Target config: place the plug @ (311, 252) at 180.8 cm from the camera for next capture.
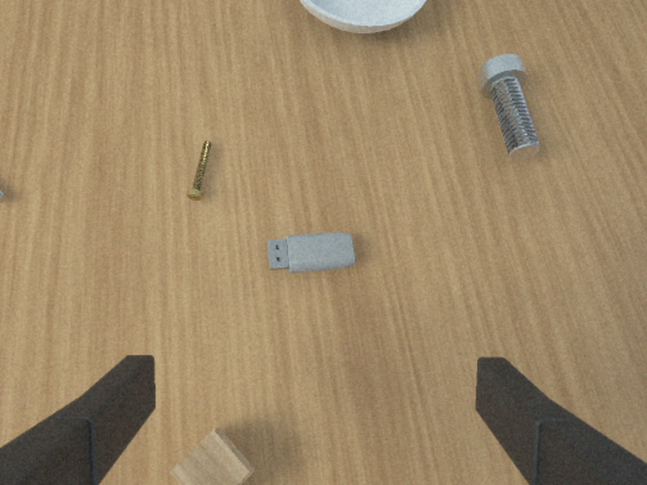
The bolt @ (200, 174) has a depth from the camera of 22.8 cm.
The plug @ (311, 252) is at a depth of 21.5 cm.
